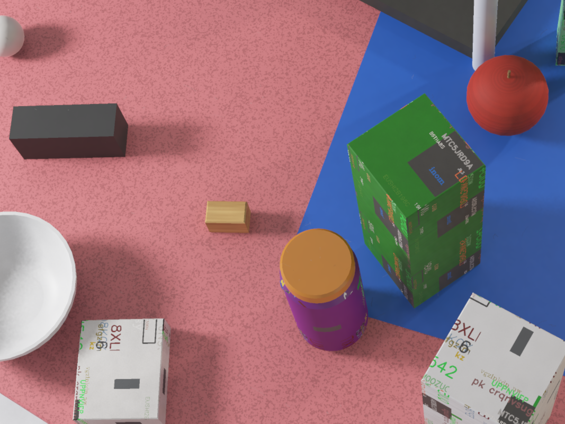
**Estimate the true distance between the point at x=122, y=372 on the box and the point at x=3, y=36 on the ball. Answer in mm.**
357

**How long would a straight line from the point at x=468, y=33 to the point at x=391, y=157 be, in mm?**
285

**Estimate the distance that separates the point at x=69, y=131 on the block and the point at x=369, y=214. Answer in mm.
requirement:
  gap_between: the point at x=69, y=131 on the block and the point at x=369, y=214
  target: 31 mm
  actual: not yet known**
303

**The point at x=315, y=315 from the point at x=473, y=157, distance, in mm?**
177

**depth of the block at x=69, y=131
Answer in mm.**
1104

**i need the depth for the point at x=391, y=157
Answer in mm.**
881

